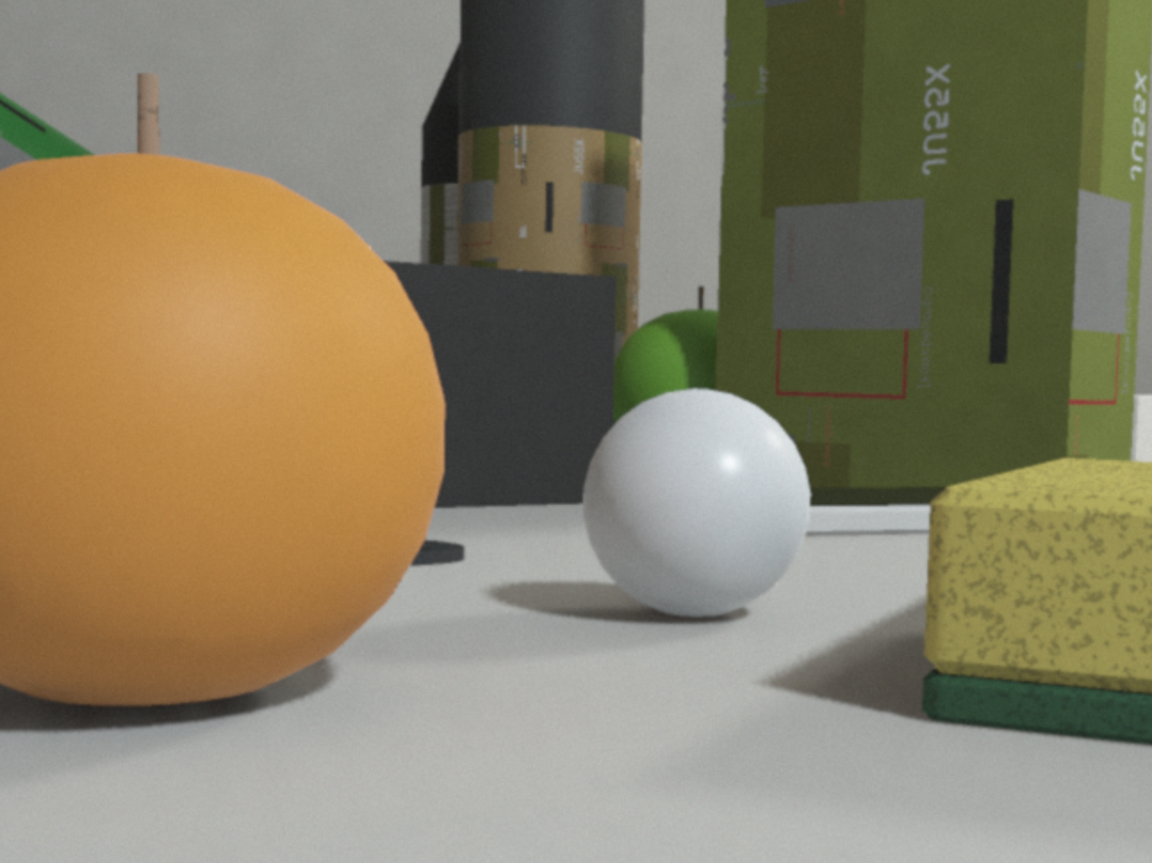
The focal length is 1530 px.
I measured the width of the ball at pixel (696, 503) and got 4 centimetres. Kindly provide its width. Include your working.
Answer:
Physical size = 4.0 cm, as given
So the width is 4.0 cm.
